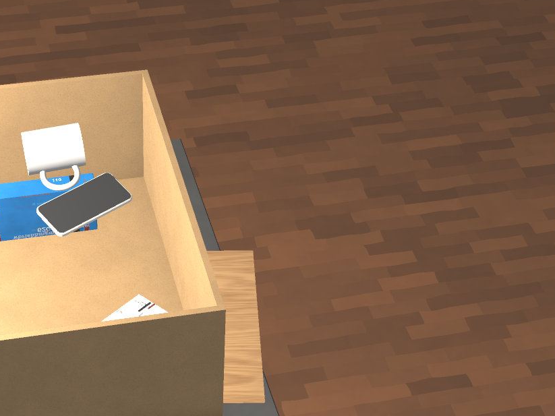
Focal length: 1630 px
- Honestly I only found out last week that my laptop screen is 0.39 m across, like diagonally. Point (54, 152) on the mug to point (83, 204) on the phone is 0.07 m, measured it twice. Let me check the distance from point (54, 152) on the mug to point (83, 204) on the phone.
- According to the information above, 0.07 m.
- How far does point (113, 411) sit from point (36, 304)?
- It comes to 0.23 m.
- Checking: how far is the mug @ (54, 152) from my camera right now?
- That's 1.9 m.
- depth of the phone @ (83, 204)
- That's 1.89 m.
